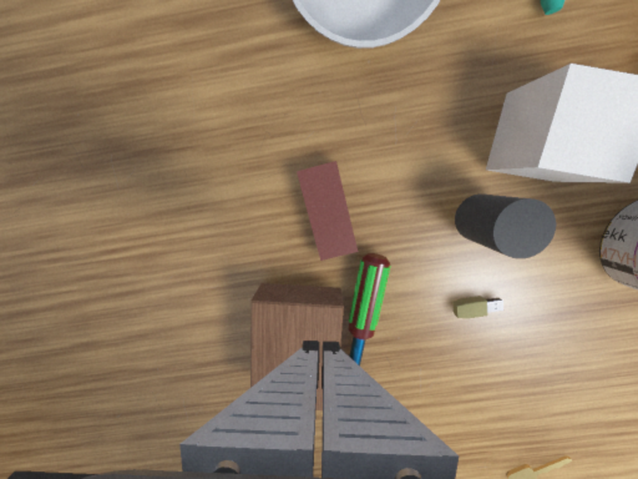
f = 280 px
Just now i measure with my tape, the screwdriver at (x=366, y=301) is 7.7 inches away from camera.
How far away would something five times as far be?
38.5 inches.
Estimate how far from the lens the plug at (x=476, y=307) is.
8.1 inches.
